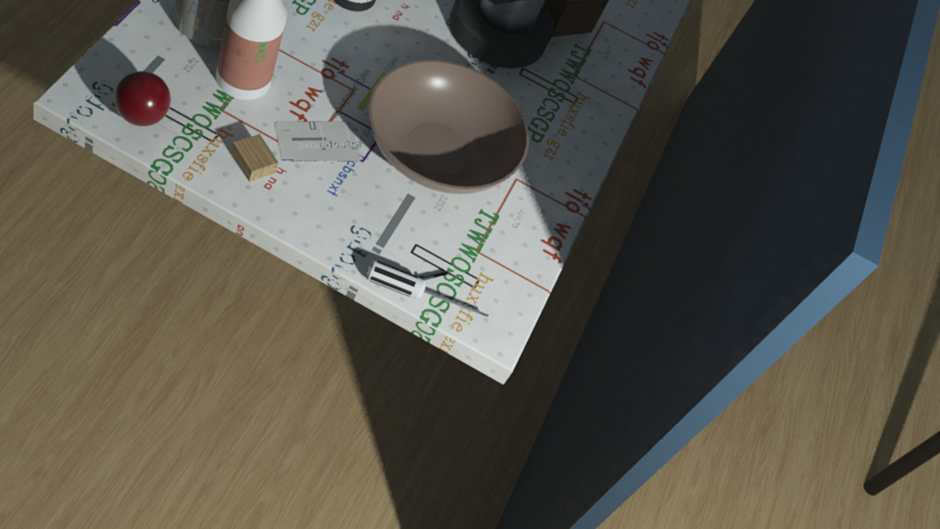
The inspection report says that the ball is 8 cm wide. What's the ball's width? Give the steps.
Physical span ≈ 8.0 cm (as stated)
No estimate is needed, so the answer is 8.0 cm.
